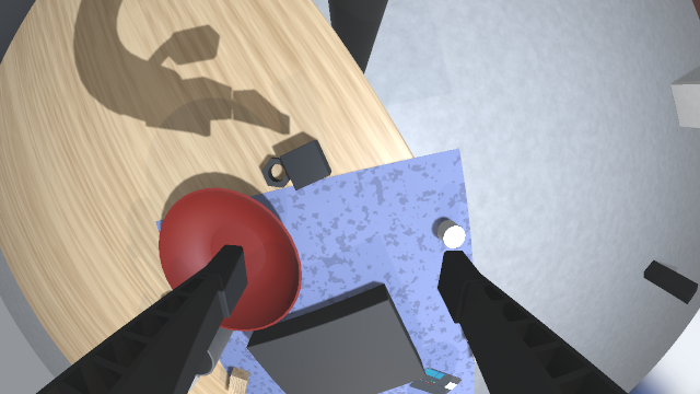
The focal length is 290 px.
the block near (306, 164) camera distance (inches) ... 11.6
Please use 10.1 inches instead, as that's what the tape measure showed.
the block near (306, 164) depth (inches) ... 10.1
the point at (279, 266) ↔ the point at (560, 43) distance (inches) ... 60.6
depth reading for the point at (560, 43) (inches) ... 39.2
